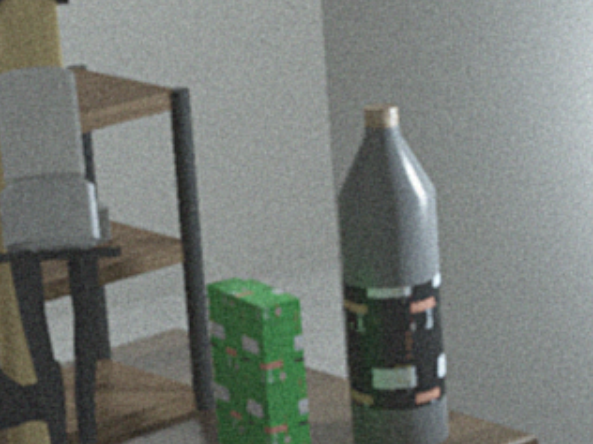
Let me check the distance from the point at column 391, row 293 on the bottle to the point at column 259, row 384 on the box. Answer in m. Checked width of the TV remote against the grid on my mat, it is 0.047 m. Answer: ~0.16 m.
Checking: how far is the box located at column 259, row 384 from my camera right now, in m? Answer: ~2.9 m.
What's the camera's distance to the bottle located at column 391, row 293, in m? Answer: ~2.97 m.
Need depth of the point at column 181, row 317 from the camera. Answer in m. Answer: ~6.13 m.
